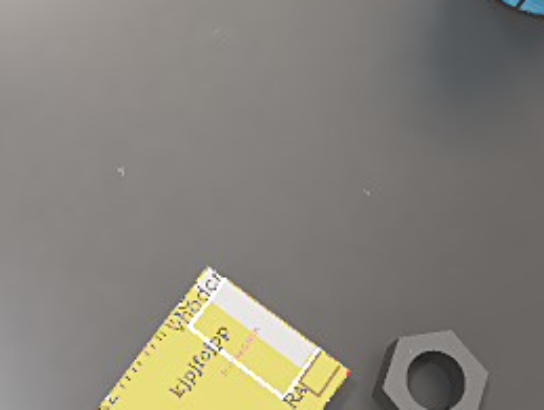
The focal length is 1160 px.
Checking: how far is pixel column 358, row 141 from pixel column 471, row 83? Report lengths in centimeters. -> 5.2
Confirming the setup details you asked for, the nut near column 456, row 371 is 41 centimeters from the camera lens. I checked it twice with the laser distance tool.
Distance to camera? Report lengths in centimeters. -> 41
